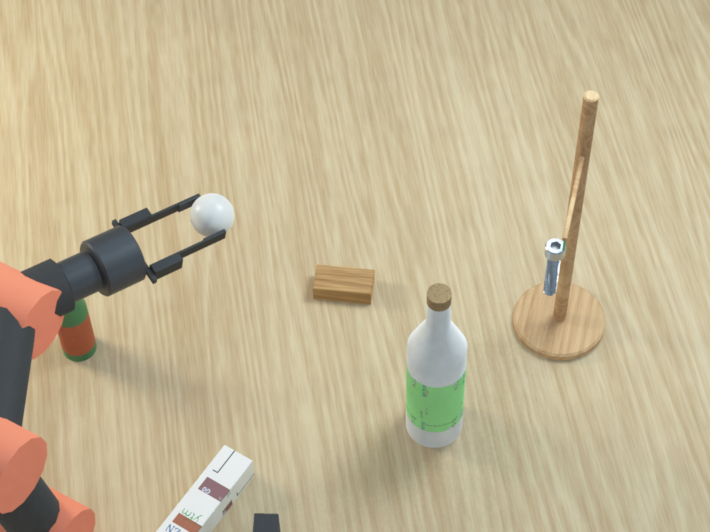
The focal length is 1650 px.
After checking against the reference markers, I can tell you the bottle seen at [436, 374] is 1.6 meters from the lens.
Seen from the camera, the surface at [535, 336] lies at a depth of 1.8 meters.
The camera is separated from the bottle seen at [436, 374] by 1.6 meters.
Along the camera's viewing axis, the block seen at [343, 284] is 1.8 meters out.
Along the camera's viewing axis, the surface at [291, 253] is 1.9 meters out.
